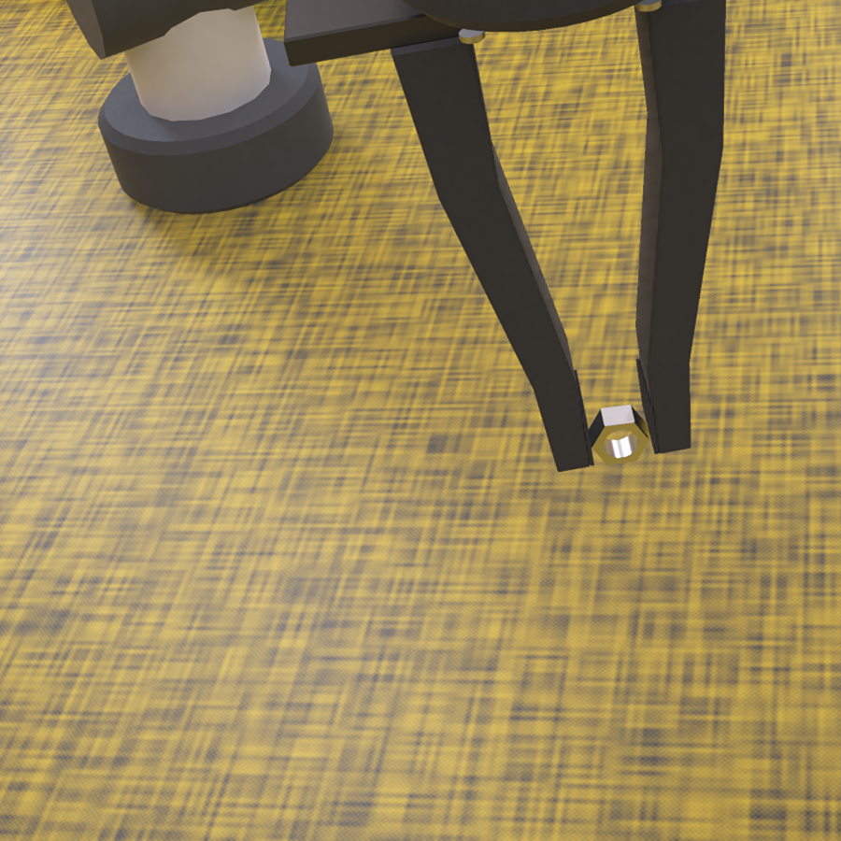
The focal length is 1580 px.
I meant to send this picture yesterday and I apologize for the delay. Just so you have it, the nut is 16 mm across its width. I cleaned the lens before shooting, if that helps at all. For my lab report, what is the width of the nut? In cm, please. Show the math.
Physical size = 1.6 cm (as stated)
So the width is 1.6 cm.
